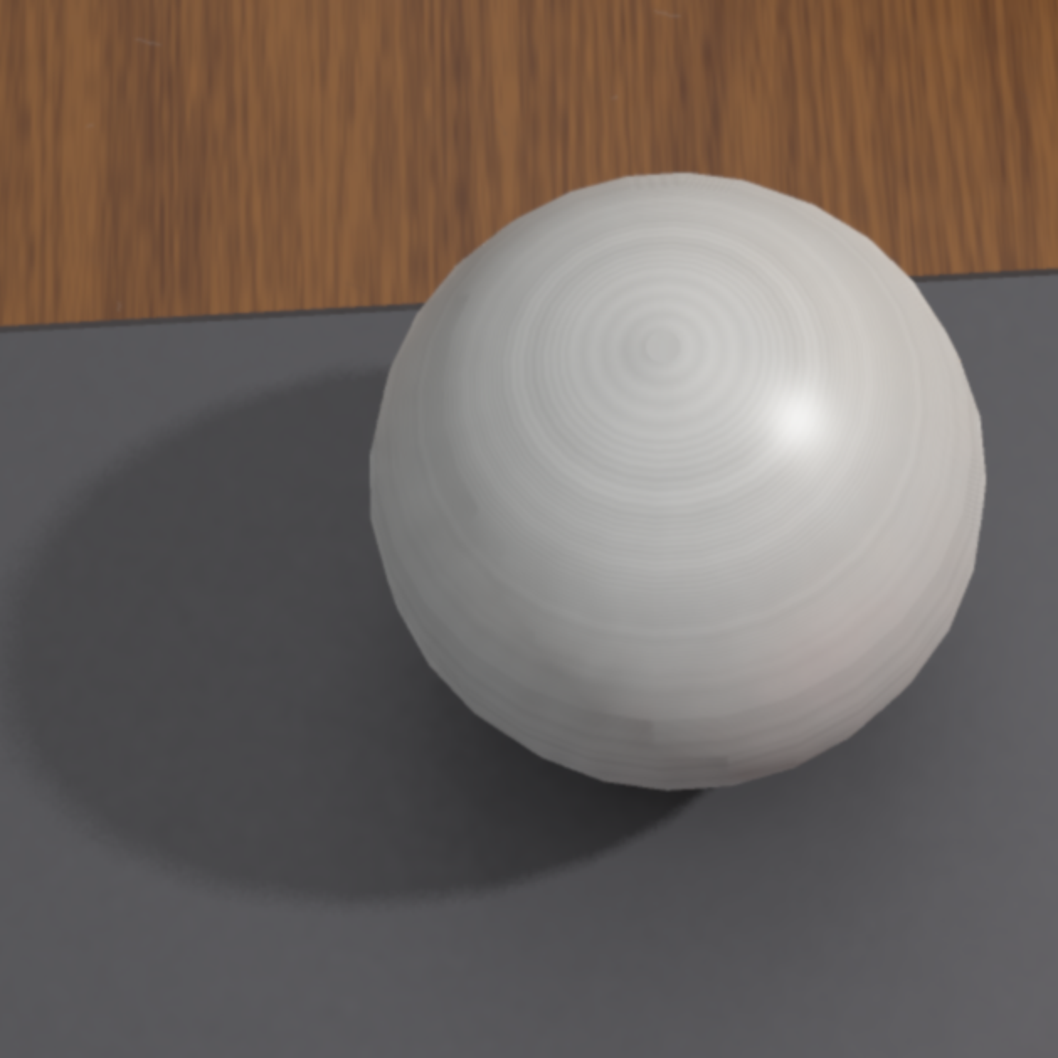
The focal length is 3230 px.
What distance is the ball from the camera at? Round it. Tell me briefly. Its depth is about 32 cm.
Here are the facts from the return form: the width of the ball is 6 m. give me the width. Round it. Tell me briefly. I think there's been a mix-up: it looks like 6 cm, not 6 m.
